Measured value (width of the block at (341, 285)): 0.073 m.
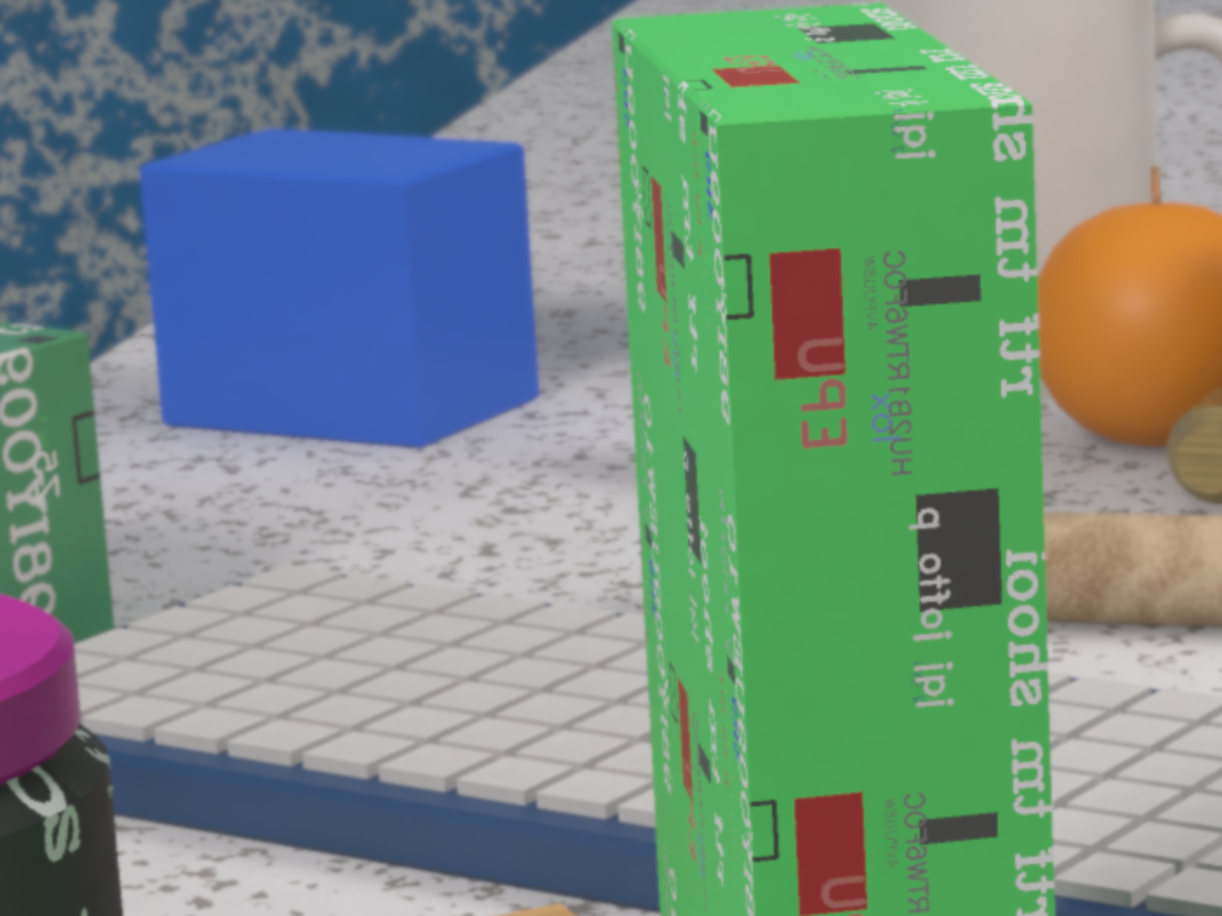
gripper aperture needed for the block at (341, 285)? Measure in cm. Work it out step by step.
Physical size = 7.3 cm (given)
No estimate is needed, so the answer is 7.3 cm.
